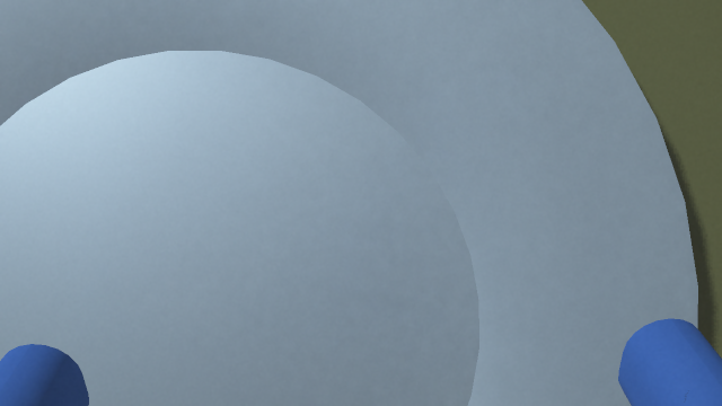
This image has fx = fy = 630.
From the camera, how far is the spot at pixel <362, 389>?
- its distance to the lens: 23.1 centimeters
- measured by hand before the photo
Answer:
23.1 centimeters
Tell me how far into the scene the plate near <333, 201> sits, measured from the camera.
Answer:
Approx. 22.6 centimeters
